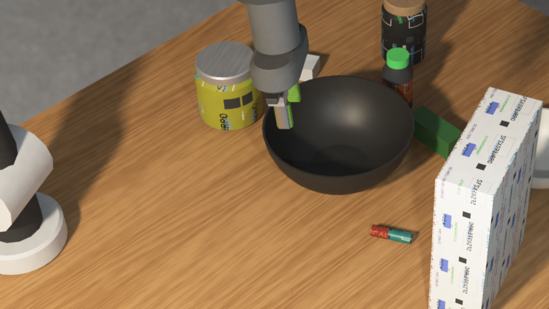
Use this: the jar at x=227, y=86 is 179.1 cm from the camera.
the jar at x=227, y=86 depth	179.1 cm.
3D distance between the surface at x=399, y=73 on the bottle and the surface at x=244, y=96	26.4 cm.
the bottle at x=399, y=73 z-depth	180.6 cm.
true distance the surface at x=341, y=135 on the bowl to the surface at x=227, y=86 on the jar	21.2 cm.
